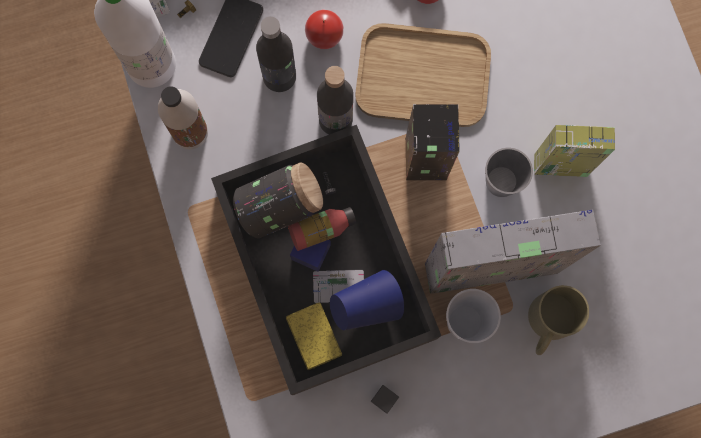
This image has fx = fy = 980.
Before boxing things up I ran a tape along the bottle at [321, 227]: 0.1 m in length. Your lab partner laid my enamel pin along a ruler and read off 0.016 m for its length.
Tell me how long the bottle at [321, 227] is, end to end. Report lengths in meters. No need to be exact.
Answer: 0.1 m
